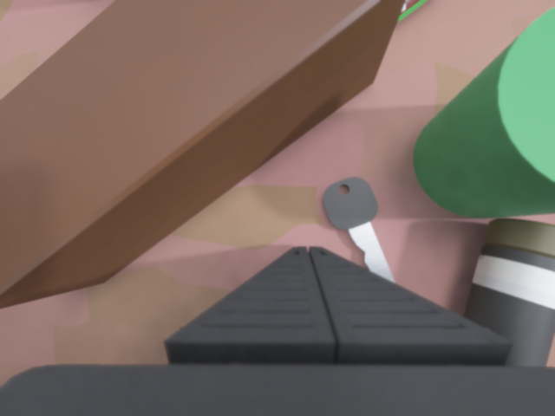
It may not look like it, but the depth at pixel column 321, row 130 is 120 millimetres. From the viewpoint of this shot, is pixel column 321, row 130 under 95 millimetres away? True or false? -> False.
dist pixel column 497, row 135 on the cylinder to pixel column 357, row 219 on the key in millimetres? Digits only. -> 57
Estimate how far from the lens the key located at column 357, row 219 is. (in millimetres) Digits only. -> 108
